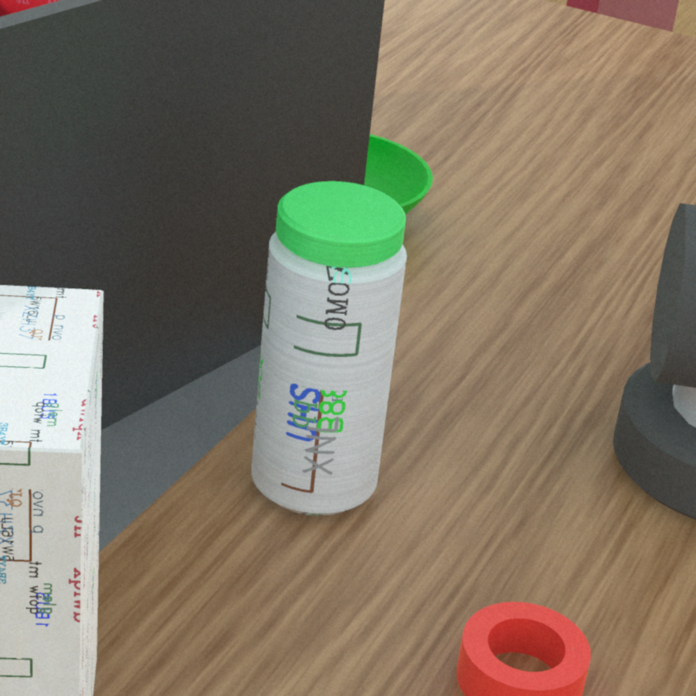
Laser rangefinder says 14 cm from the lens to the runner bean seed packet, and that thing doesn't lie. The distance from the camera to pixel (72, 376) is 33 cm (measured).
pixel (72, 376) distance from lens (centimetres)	33
